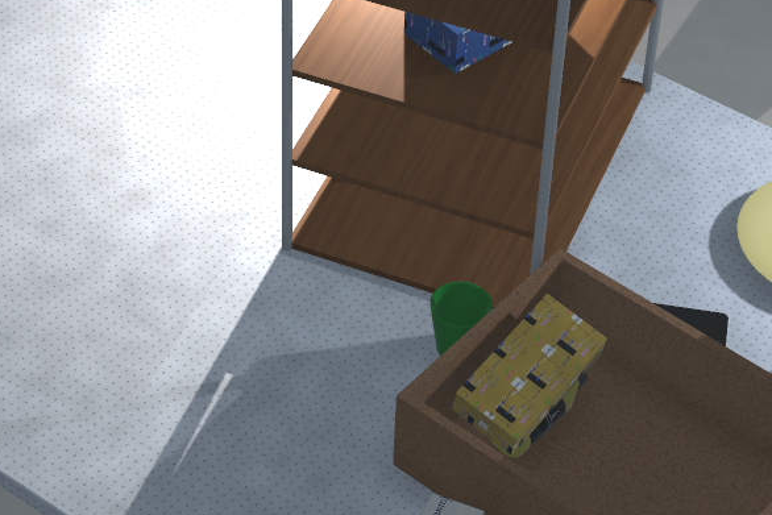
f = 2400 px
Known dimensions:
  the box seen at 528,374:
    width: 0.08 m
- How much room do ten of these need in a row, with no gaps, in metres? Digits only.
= 0.8
